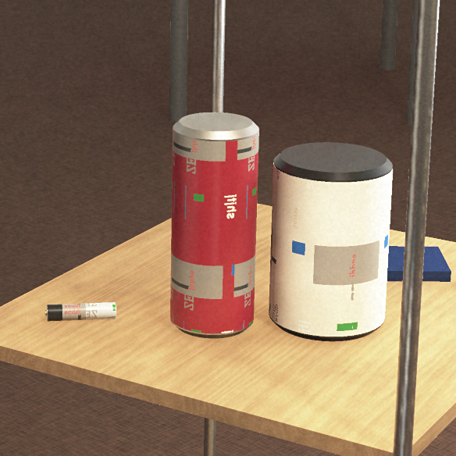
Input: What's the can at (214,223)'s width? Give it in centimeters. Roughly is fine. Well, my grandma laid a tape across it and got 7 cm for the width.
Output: 7 cm wide.
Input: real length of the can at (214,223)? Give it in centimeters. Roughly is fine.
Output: 19 cm end to end.
